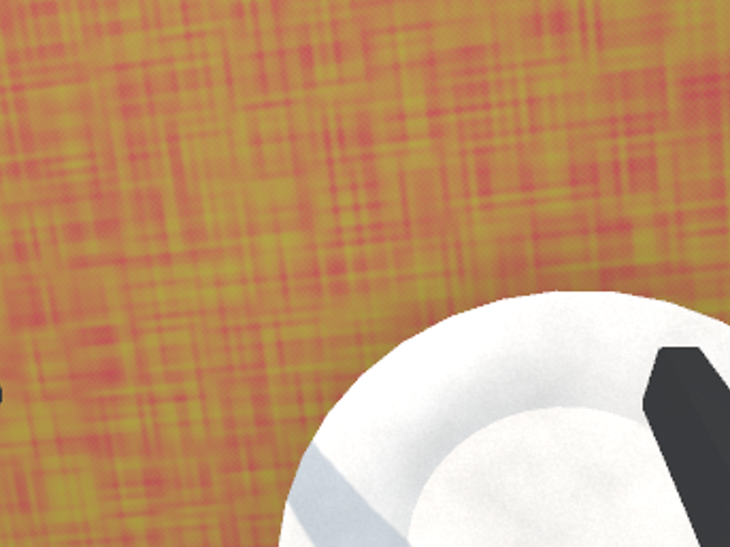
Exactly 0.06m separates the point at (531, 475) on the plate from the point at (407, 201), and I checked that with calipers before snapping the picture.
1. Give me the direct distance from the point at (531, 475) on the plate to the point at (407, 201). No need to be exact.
0.06m
